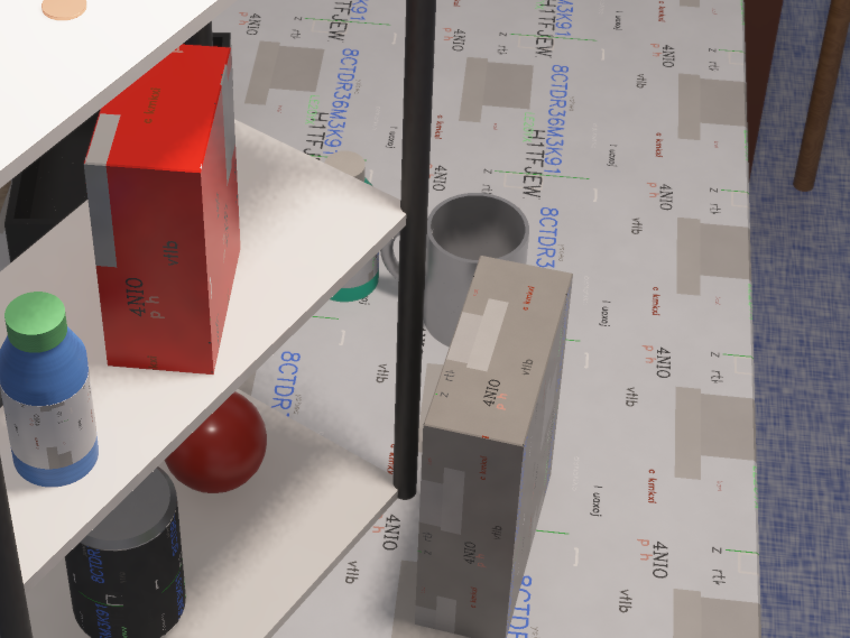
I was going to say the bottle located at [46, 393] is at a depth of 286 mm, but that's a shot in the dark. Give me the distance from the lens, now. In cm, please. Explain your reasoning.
Real size ≈ 4.5 cm
Edge pixels: (2, 395), (90, 382)
Size in pixels = √((90 − 2)² + (395 − 382)²) = 89 px
Focal length ≈ 2020 px
Depth = focal length × real size ÷ size in pixels = 2020 × 4.5 ÷ 89 = 102.1 cm
